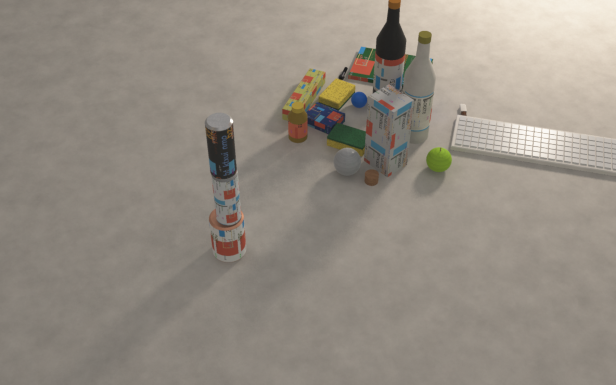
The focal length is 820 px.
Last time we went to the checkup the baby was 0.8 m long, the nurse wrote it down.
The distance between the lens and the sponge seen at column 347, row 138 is 2.1 m.
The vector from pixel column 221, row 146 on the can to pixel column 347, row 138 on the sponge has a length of 0.6 m.
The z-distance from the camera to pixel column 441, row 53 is 2.4 m.
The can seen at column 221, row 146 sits 1.6 m from the camera.
